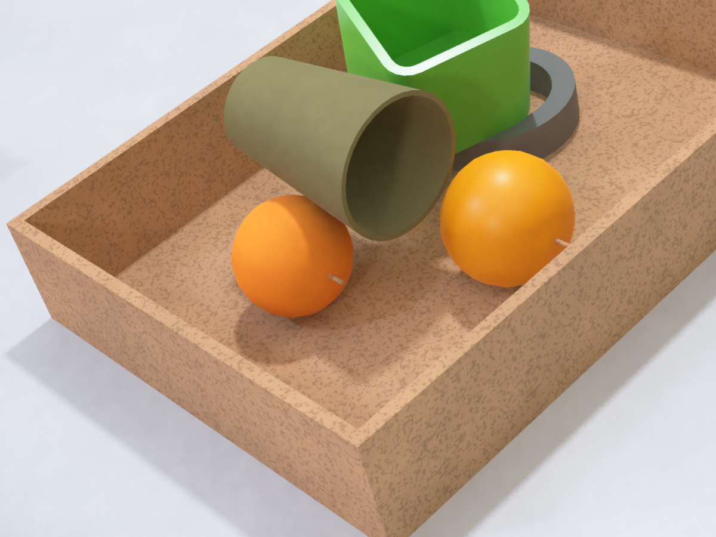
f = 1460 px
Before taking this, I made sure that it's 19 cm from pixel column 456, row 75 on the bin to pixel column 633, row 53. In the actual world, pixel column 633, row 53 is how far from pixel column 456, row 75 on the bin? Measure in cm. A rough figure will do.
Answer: I get 19 cm.
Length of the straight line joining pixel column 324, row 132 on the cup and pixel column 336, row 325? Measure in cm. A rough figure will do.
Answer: 12 cm
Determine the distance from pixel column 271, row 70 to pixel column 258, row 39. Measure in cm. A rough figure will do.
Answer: I get 28 cm.
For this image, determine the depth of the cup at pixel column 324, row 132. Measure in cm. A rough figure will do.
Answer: It's 76 cm away.
